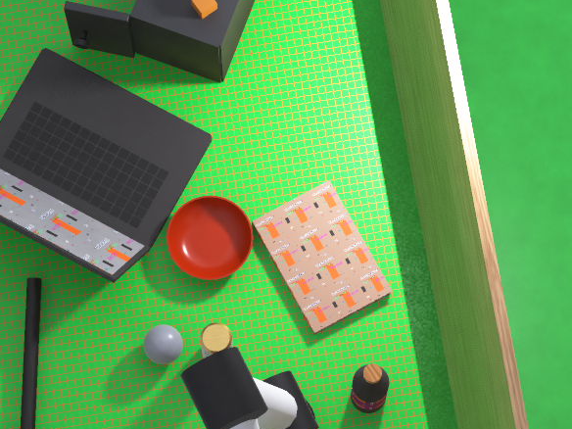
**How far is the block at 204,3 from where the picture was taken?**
4.79m

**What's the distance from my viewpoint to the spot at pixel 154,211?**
4.96m

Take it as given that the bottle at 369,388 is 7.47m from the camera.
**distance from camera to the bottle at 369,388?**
7.47m

